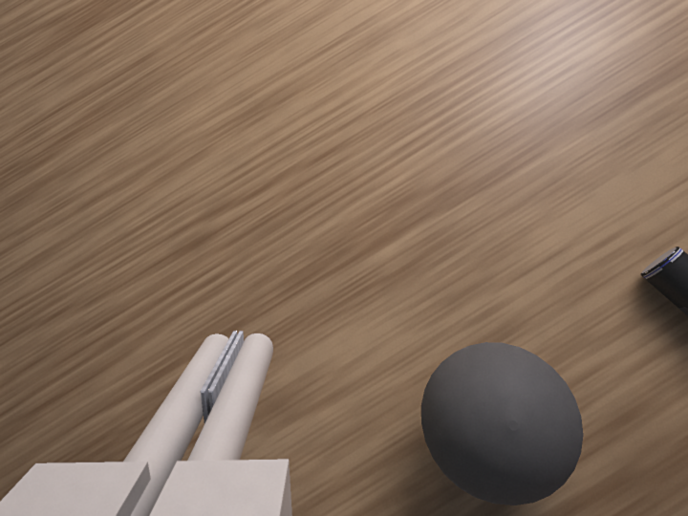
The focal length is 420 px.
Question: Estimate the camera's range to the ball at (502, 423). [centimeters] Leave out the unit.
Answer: 13.3

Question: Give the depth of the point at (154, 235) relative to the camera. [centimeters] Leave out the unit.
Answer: 23.9

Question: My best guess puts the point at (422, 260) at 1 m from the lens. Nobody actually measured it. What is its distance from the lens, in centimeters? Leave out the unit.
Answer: 21

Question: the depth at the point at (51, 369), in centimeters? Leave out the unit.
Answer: 22.6

